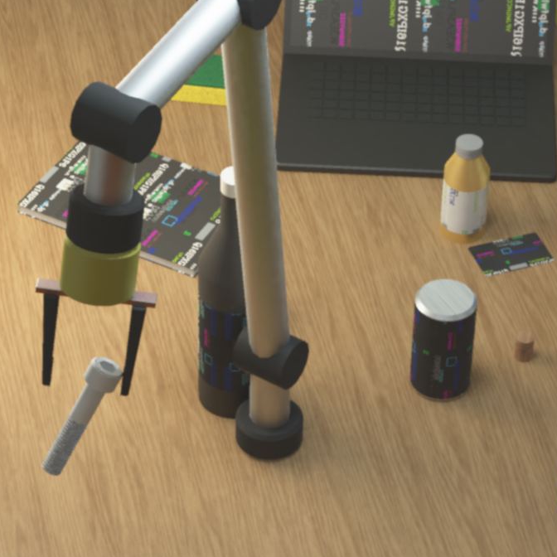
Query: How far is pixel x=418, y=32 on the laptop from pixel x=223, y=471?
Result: ~0.77m.
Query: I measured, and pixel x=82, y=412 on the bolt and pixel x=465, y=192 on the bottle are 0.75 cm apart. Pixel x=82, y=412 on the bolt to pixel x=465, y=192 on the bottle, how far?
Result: Roughly 0.75m. The 0.75 cm figure must have the wrong number or unit.
